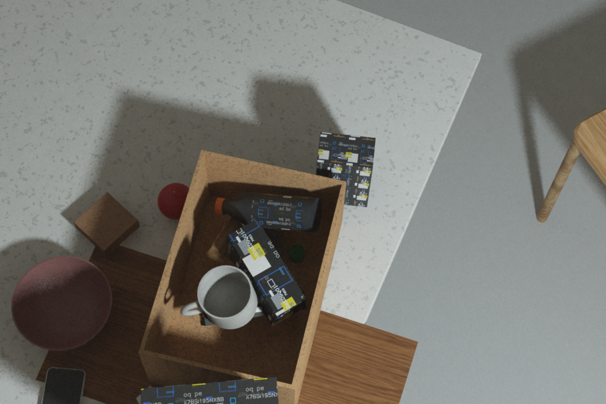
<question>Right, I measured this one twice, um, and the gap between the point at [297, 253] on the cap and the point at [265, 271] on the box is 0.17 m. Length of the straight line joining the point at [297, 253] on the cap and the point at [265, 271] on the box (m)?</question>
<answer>0.17 m.</answer>
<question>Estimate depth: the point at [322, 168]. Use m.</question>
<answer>2.04 m.</answer>
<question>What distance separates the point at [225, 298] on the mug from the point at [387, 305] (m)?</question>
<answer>0.99 m.</answer>
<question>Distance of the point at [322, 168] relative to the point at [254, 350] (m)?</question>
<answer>0.34 m.</answer>
